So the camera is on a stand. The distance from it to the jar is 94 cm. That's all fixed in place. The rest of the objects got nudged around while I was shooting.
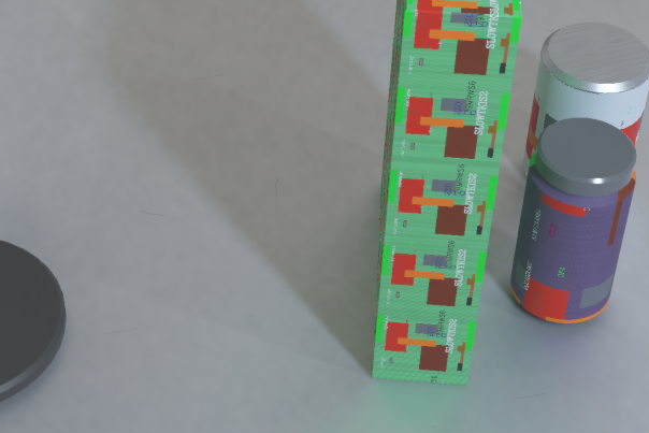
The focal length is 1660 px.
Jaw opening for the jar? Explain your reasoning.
Depth = 94.0 cm (your figure)
Opposite edges: (522, 210), (623, 230)
Apparent size = √((623 - 522)² + (230 - 210)²) = 103 px
Actual size = depth × apparent size / focal length = 94.0 × 103 / 1660 = 5.8 cm
